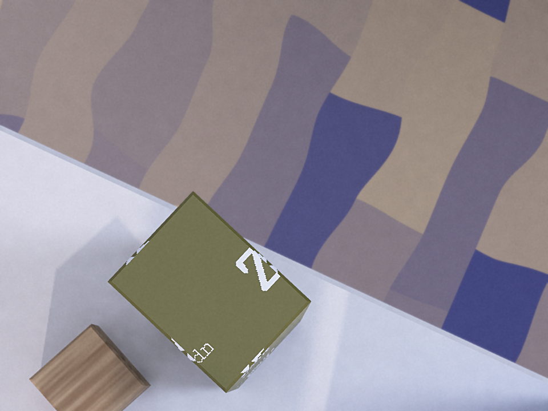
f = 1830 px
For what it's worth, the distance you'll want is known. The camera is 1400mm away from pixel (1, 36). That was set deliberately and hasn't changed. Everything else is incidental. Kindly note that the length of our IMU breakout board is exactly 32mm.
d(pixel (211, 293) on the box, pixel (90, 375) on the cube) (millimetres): 161
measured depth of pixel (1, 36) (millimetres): 1400
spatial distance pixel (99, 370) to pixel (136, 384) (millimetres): 14
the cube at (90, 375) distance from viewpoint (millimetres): 626
